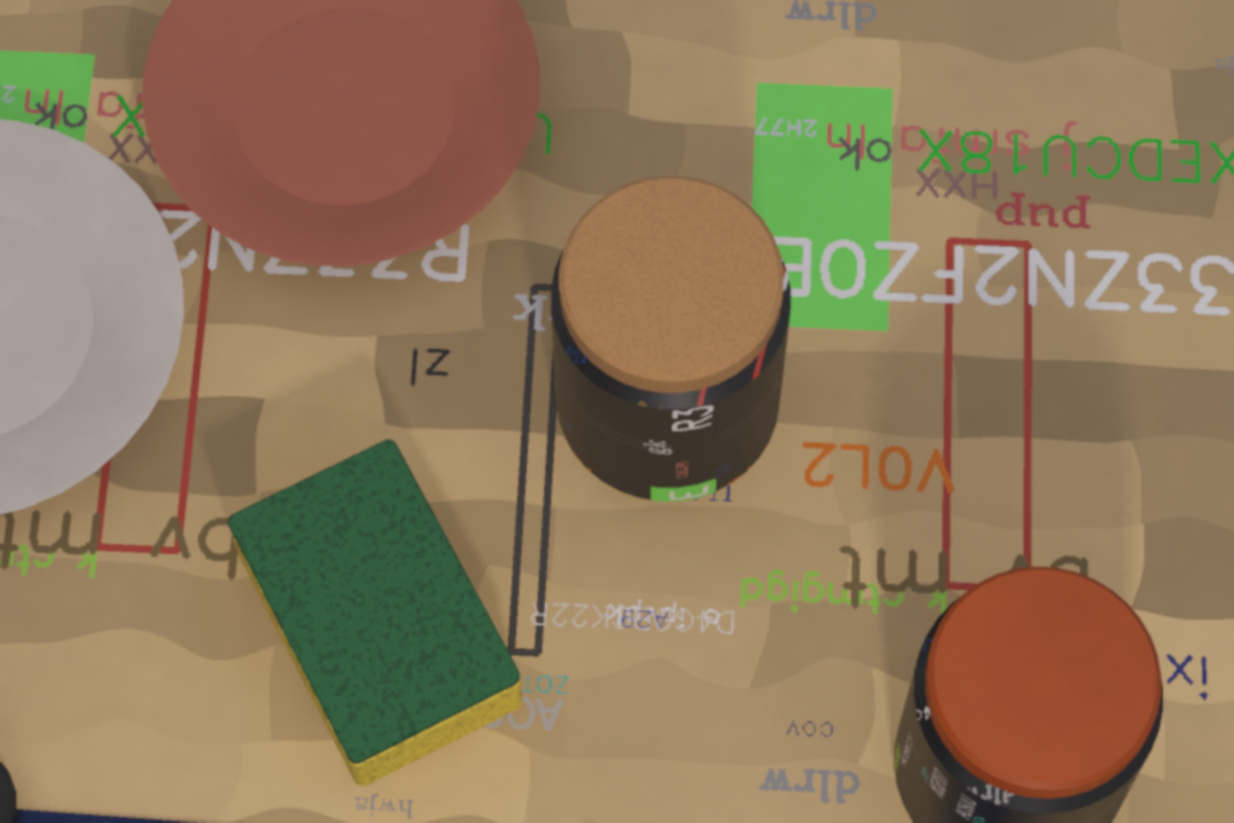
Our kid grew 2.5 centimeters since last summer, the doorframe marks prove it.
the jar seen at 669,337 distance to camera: 117.4 centimeters
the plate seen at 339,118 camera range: 134 centimeters
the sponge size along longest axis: 11.5 centimeters
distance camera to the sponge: 122.4 centimeters
